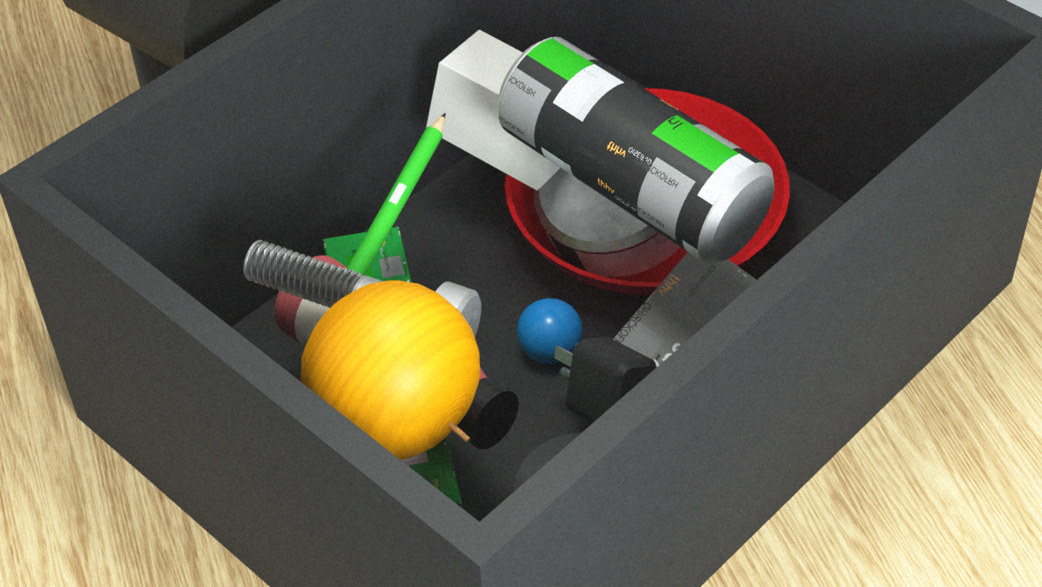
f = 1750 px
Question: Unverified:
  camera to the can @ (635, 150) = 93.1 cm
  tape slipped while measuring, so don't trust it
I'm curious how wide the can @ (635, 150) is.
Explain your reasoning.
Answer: Distance ~ 81.3 cm
Endpoints: (604, 196), (663, 101)
Size in pixels = sqrt((663 - 604)**2 + (196 - 101)**2) = 112 px
Real size = distance * size in pixels / focal length = 81.3 * 112 / 1750 = 5.2 cm
